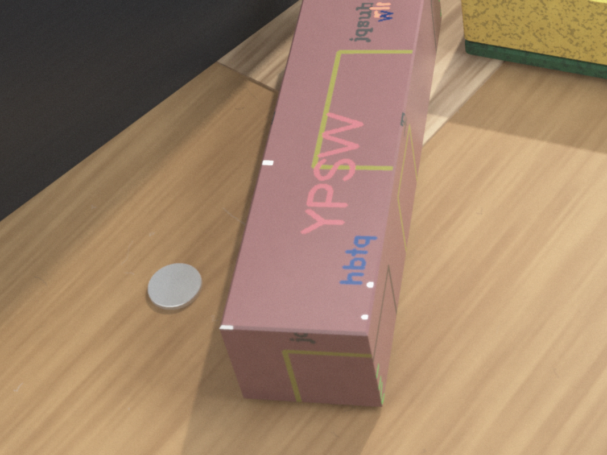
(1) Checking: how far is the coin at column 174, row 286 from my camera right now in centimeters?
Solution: roughly 44.6 cm
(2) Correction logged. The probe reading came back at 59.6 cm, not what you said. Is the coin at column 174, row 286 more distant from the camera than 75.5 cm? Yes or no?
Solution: no
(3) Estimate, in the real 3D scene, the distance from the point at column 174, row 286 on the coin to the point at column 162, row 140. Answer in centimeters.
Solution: roughly 9.7 cm
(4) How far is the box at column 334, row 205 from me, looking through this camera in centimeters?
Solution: roughly 54.4 cm
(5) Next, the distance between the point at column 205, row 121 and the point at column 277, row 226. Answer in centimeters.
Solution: roughly 14 cm
